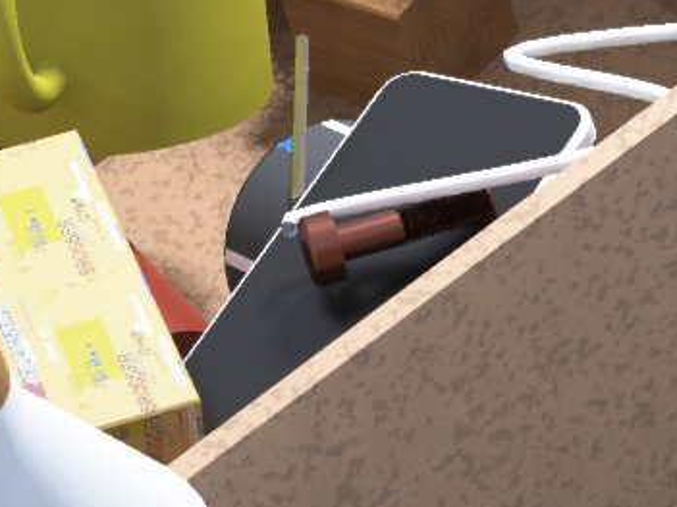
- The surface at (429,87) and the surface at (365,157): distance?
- 0.1 feet
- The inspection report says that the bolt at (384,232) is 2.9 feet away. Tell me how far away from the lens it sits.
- 2.9 feet
